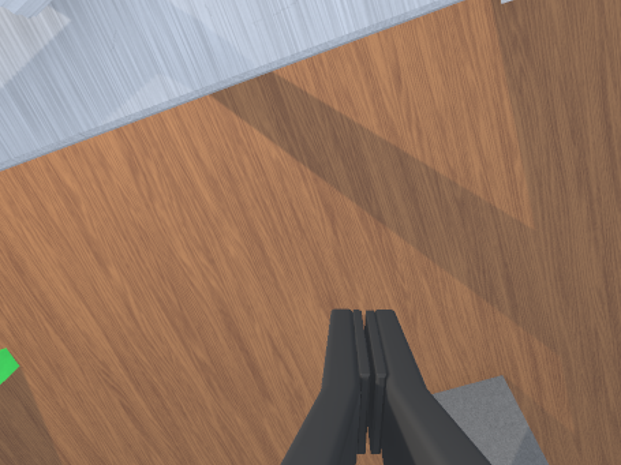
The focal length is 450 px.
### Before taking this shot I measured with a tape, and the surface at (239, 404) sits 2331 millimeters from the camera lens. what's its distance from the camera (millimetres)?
2331

